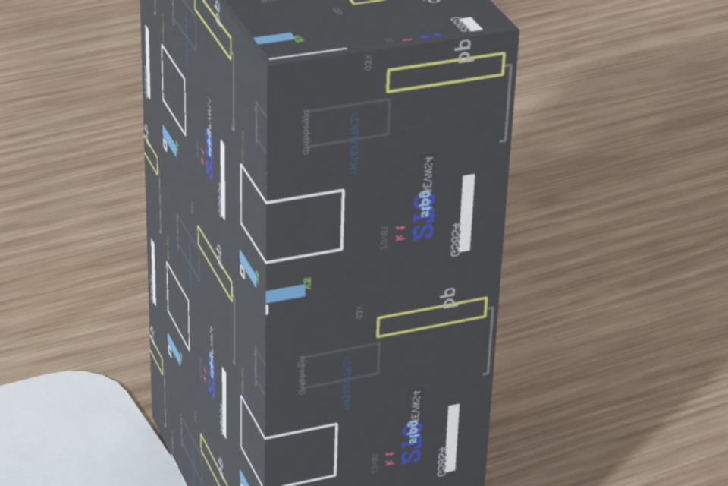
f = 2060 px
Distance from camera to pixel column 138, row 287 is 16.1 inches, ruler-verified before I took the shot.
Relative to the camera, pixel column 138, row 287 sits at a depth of 16.1 inches.
